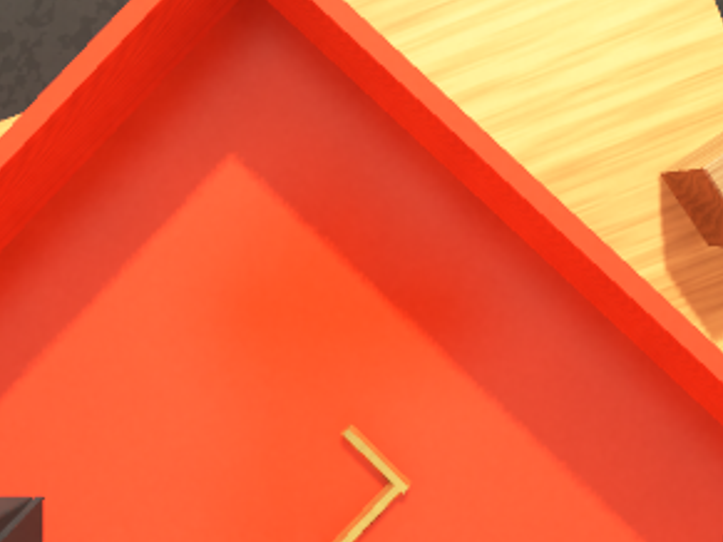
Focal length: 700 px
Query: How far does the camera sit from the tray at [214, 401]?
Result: 20.6 cm
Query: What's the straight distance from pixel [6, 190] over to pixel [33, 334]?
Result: 5.2 cm
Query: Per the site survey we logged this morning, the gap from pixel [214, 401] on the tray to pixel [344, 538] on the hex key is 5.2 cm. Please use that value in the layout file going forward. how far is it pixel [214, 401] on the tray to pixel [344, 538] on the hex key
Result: 5.2 cm
